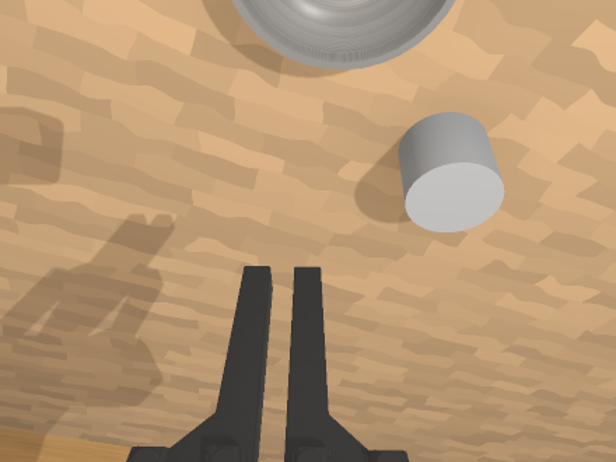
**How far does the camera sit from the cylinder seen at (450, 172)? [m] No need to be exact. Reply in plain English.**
Estimated at 0.22 metres.

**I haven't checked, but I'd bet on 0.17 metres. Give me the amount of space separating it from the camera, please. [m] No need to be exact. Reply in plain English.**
I'd say 0.22 metres.

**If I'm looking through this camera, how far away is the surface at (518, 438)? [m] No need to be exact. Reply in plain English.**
I'd estimate 0.53 metres.

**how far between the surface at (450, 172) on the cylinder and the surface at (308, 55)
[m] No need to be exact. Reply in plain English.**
Approximately 0.08 metres.

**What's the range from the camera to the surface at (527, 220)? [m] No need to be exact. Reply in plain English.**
The depth is 0.29 metres.

